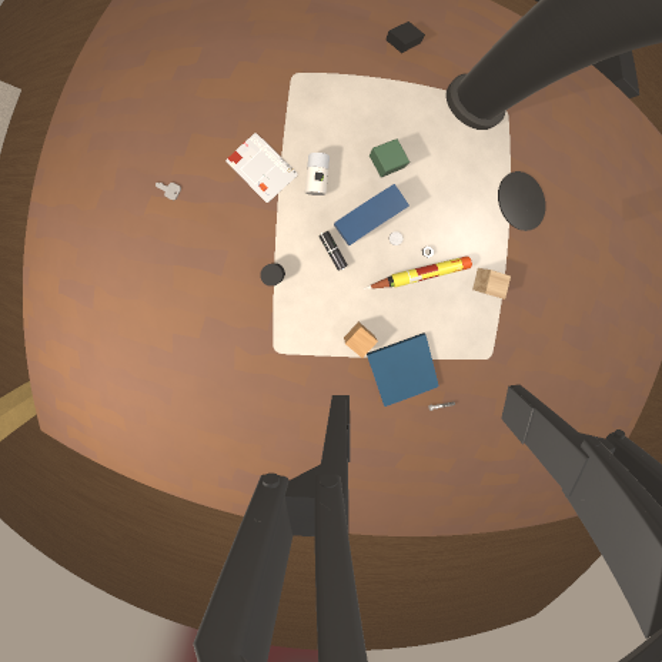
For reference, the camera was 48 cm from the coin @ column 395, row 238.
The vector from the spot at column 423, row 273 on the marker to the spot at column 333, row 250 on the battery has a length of 15.2 cm.
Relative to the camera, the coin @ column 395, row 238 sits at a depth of 48 cm.
